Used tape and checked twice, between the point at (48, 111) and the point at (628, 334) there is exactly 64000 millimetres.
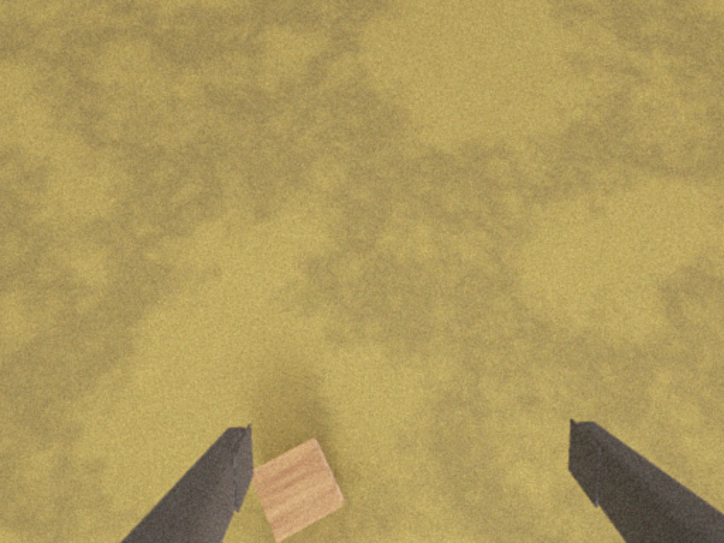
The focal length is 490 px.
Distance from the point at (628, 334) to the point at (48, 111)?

That 64000 millimetres doesn't fit this picture. I'd estimate 318 millimetres.

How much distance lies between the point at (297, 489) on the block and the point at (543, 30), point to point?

283 millimetres

